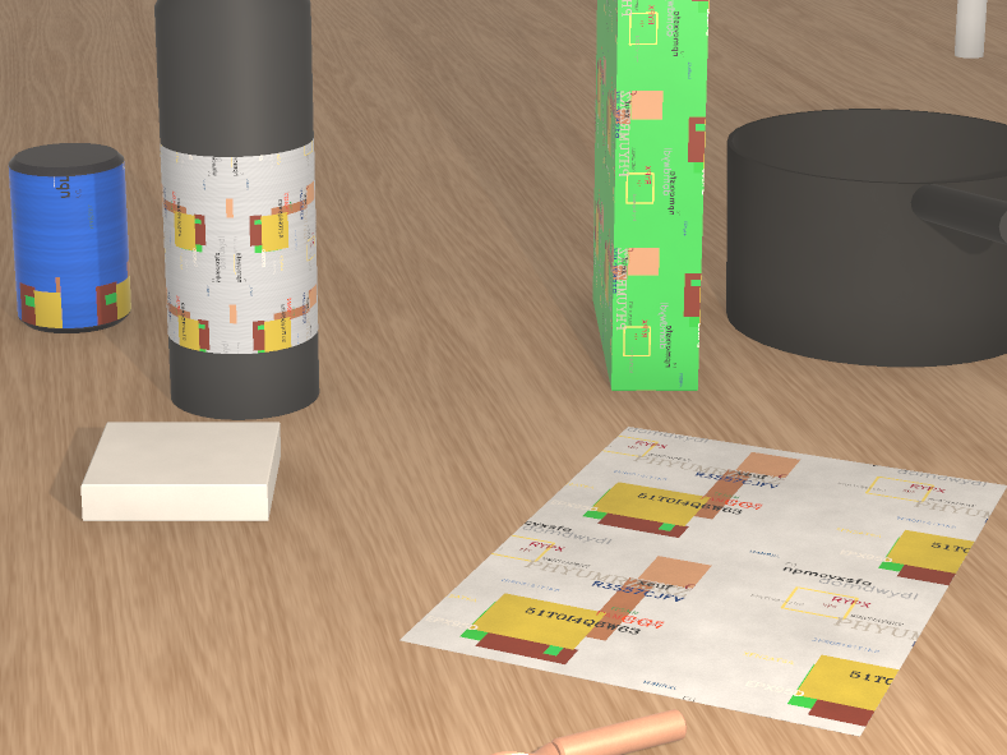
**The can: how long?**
Maybe 12.3 centimeters.

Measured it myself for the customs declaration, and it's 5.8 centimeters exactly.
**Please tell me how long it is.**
5.8 centimeters.

